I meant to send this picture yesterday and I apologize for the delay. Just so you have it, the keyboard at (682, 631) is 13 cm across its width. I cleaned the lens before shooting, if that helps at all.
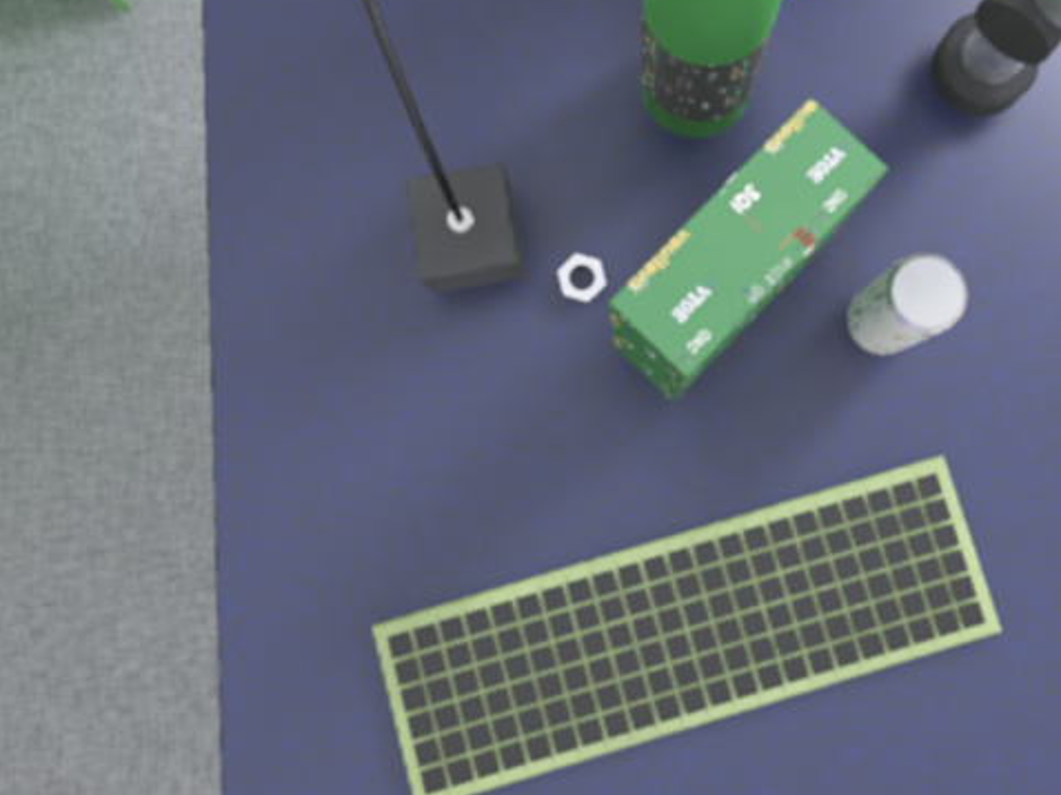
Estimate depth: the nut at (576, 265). Depth: 84.3 cm.
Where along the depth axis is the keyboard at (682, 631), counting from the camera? The camera is 80.2 cm from the keyboard at (682, 631).
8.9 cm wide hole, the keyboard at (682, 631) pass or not no
